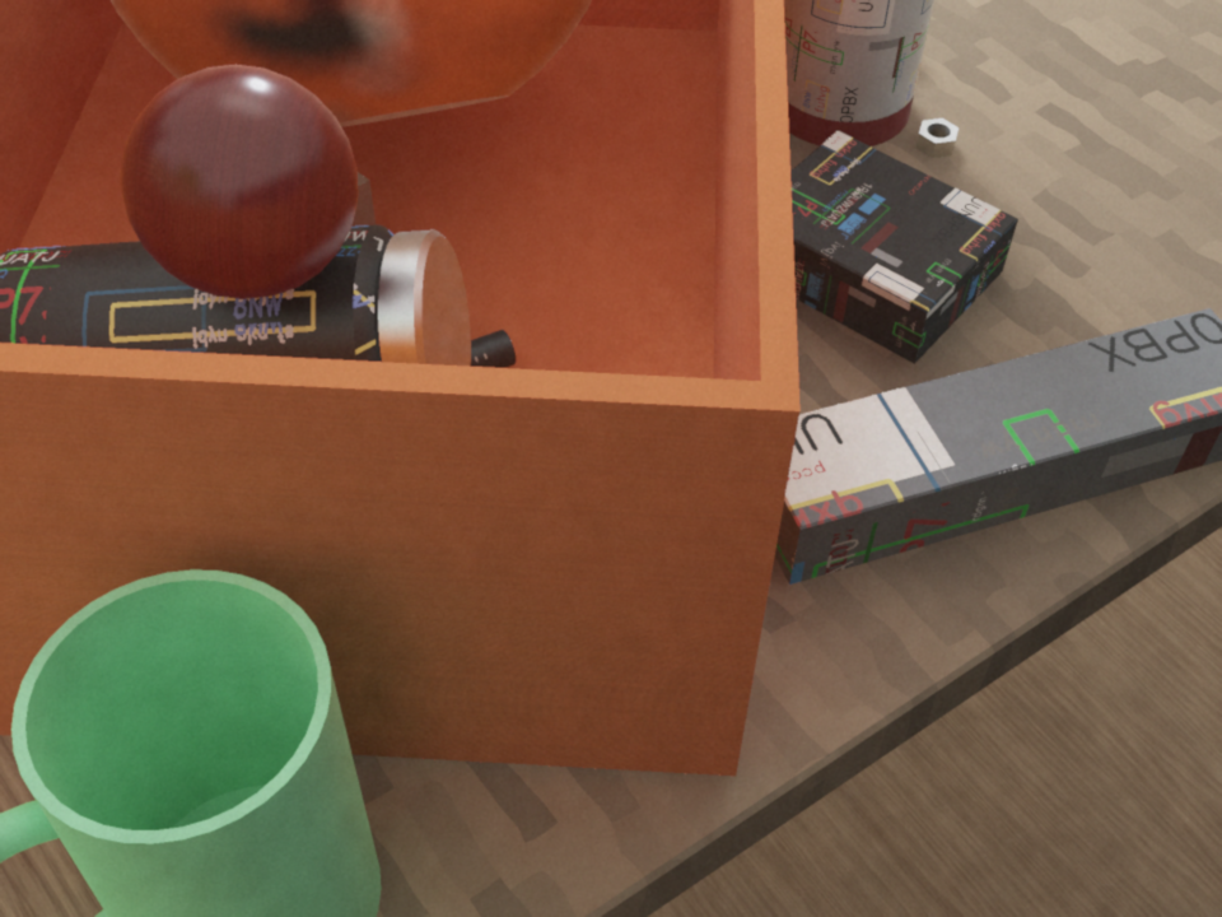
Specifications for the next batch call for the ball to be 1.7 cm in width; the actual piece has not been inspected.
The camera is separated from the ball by 39.4 cm.
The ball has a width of 6.4 cm.
